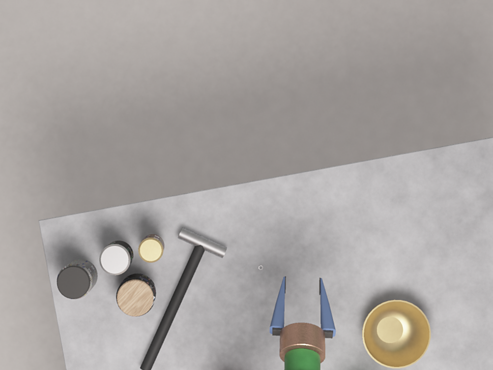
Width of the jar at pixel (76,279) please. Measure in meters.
That'd be about 0.07 meters.
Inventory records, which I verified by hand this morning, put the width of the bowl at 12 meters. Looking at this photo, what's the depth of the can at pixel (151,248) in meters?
The camera is 1.68 meters from the can at pixel (151,248).
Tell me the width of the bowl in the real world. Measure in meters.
12 meters can't be right. It looks like about 0.15 meters.
